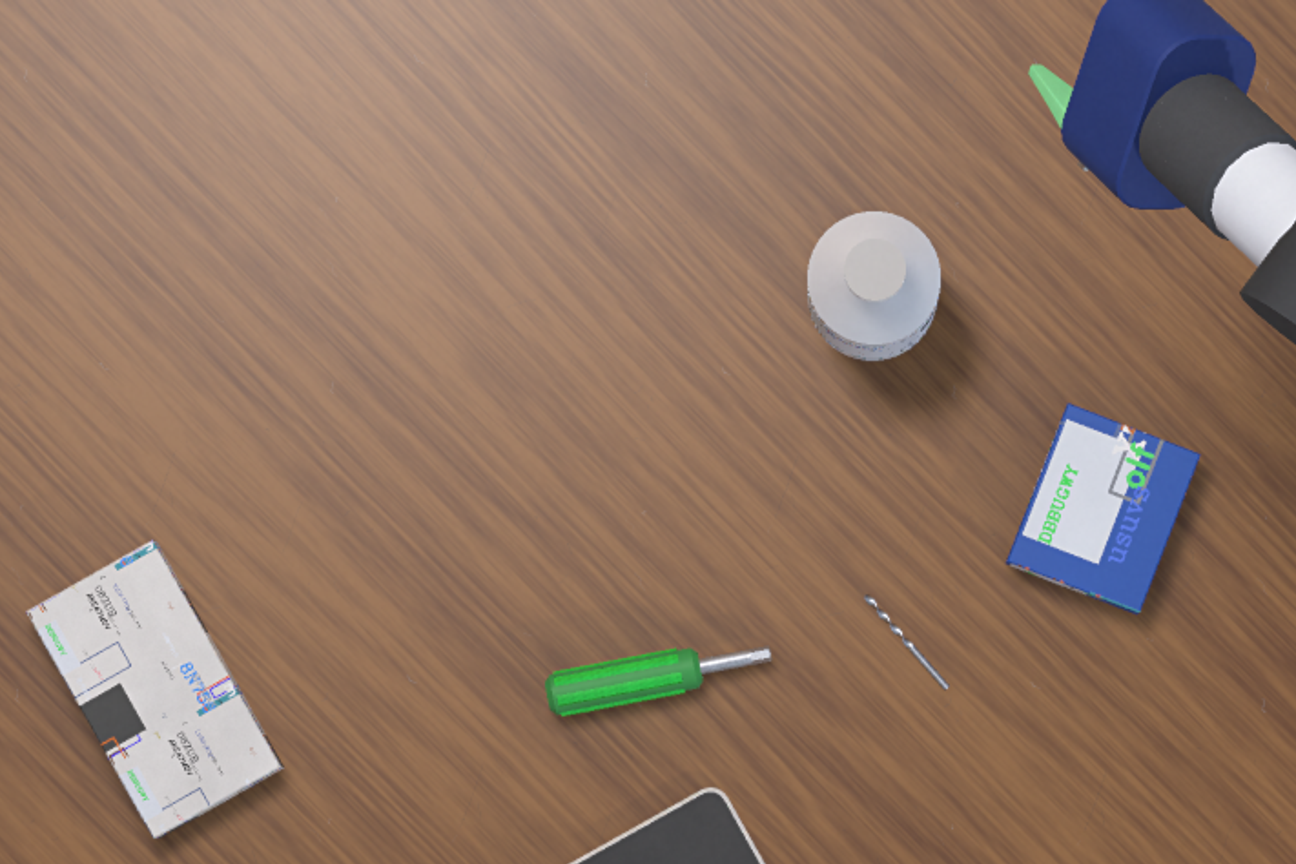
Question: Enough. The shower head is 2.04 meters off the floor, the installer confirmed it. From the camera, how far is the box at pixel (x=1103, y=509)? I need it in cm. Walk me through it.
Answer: Actual size ≈ 7.1 cm
Endpoints: (1036, 483), (1168, 534)
Size in the image = √((1168 − 1036)² + (534 − 483)²) = 142 px
Focal length ≈ 6280 px
Distance from the camera = focal length × actual size ÷ size in the image = 6280 × 7.1 ÷ 142 = 314.0 cm
